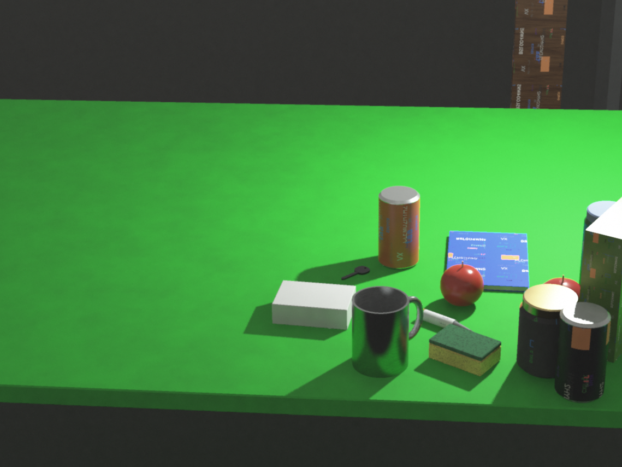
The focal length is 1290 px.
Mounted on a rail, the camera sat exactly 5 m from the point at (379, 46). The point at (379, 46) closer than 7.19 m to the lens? yes
